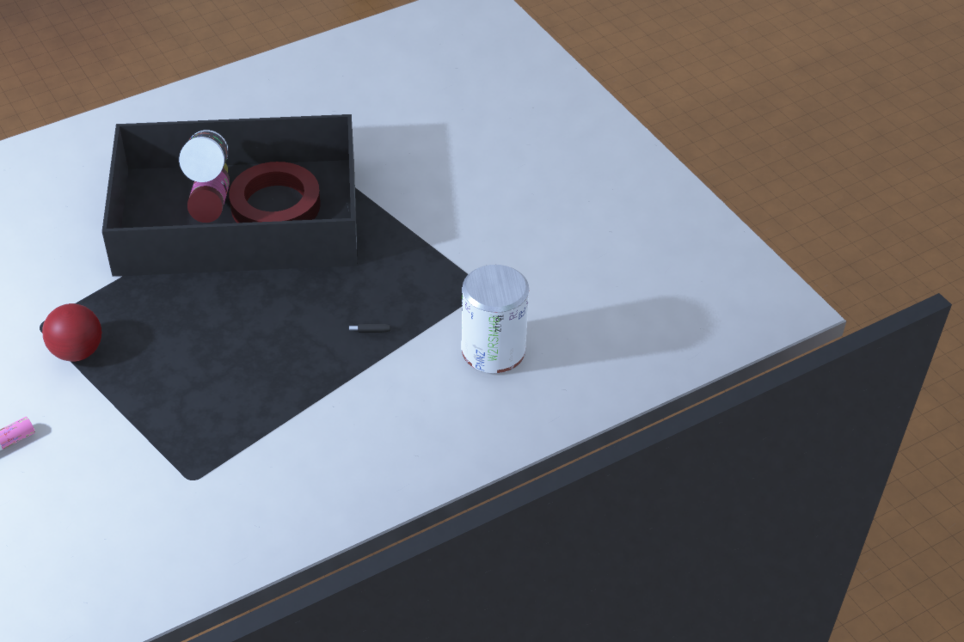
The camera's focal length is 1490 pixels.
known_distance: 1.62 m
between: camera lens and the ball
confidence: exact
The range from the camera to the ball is 1.62 m.
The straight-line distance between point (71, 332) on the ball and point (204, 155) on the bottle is 0.25 m.
